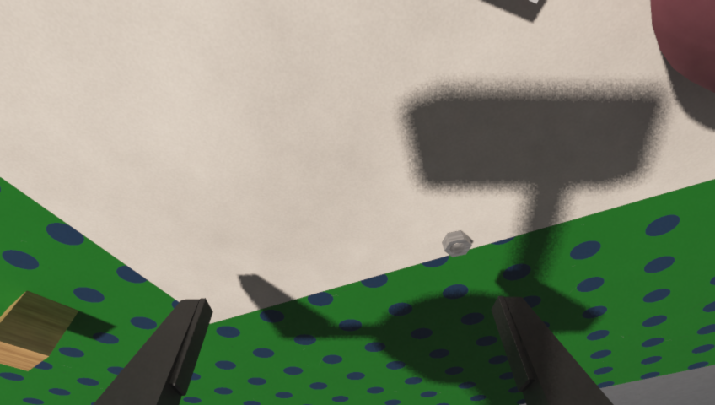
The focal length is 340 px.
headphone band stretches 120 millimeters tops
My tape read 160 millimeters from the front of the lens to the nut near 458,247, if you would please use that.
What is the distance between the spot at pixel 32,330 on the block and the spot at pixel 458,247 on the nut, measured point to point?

216 millimeters

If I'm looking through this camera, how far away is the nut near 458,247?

160 millimeters

